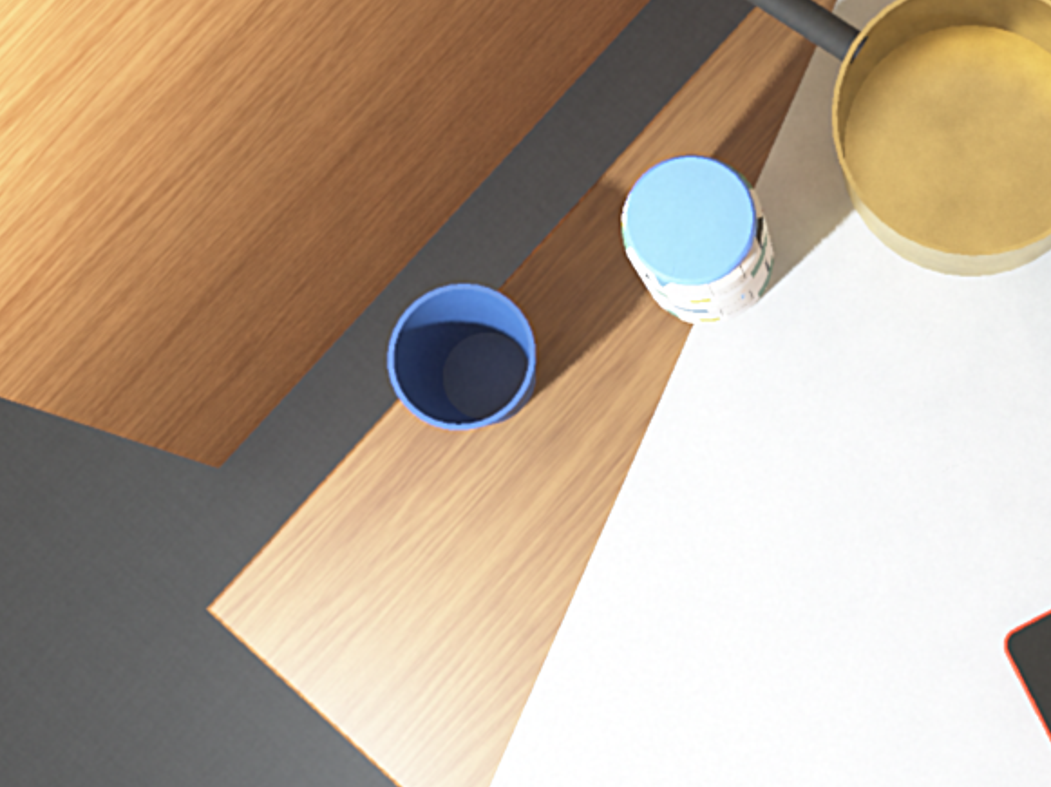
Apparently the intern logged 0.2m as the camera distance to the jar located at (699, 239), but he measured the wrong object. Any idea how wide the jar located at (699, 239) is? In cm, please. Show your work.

Distance from the camera ≈ 145.4 cm
Edges: (634, 260), (765, 217)
Span in pixels = √((765 - 634)² + (260 - 217)²) = 138 px
Focal length ≈ 2550 px
Physical span = distance from the camera × span in pixels / focal length = 145.4 × 138 / 2550 = 7.9 cm
